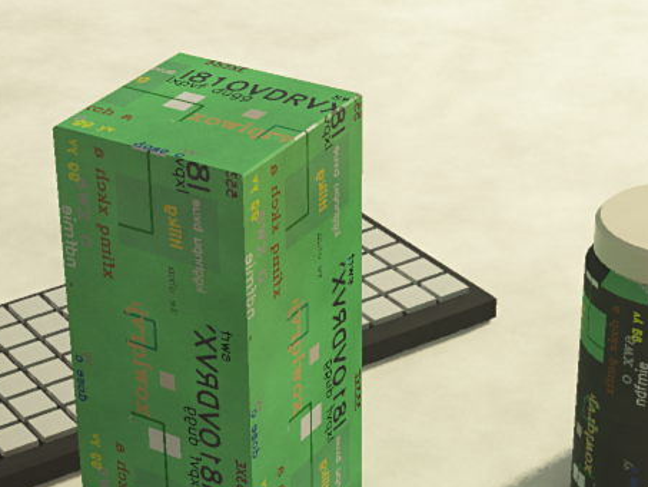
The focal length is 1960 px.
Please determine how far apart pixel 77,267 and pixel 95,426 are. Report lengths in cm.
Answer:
Approximately 6.3 cm.
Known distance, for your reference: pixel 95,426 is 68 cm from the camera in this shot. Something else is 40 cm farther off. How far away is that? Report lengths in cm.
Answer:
That comes to 108 cm.
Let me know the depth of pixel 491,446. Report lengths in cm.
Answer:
84.5 cm.
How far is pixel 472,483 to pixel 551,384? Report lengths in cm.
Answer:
Straight line: 8.6 cm.
